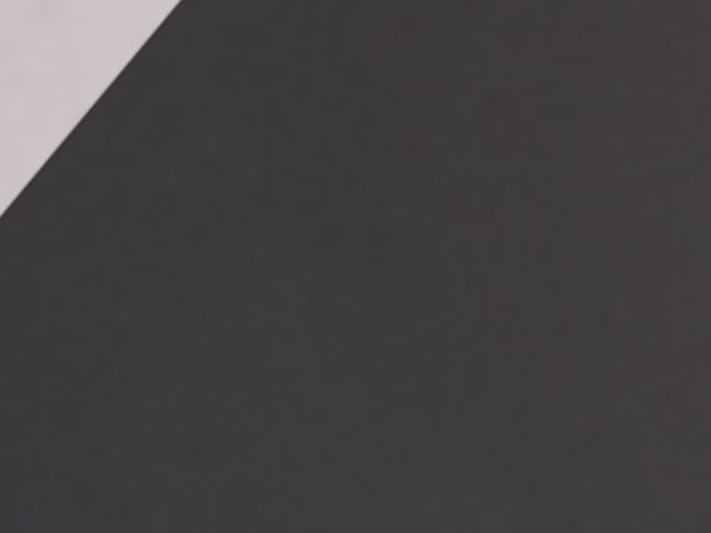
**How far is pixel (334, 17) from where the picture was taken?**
1052 mm

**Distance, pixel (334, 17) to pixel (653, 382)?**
142 mm

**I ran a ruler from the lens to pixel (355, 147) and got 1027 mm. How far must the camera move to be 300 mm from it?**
727 mm

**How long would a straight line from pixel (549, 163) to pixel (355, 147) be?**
51 mm

